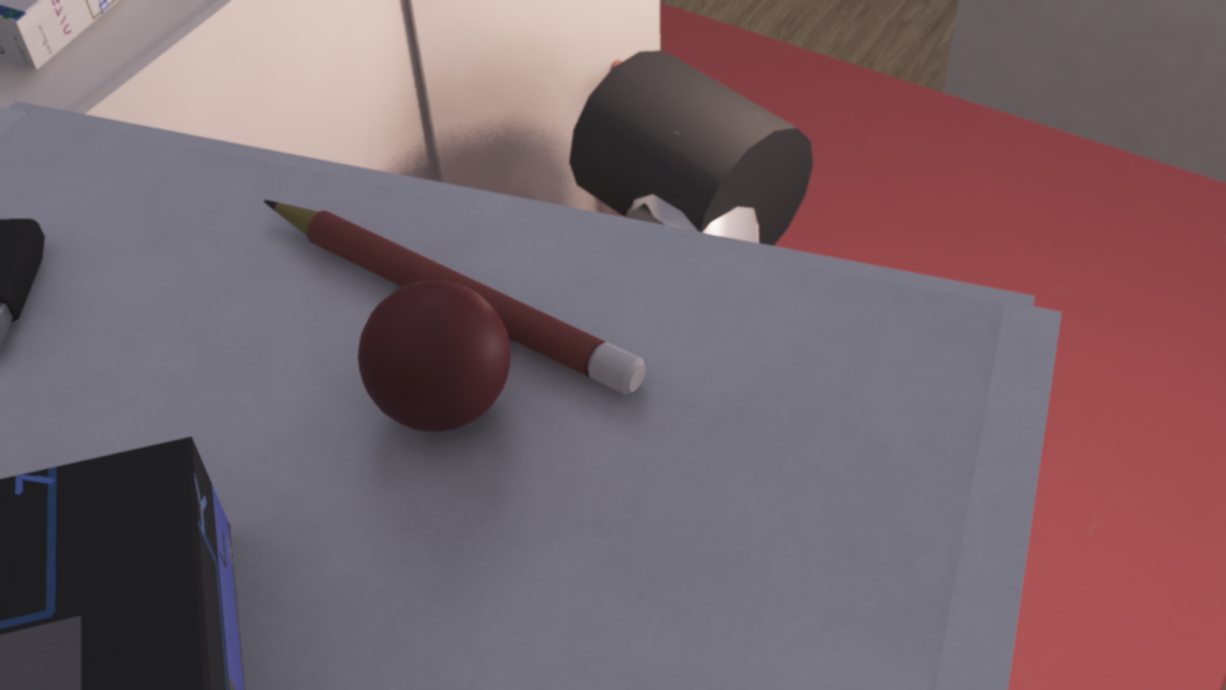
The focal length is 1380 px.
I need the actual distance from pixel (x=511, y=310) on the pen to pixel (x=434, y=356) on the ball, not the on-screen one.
about 0.033 metres

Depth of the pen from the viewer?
about 0.267 metres

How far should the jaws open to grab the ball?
about 0.027 metres

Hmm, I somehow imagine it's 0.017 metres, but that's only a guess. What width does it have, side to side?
about 0.027 metres

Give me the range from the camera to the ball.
about 0.237 metres

